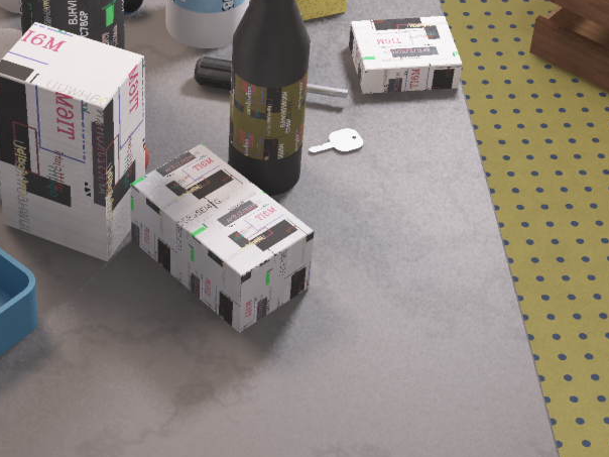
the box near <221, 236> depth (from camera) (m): 1.22
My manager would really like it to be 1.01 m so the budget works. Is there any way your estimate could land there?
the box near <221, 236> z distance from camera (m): 1.22
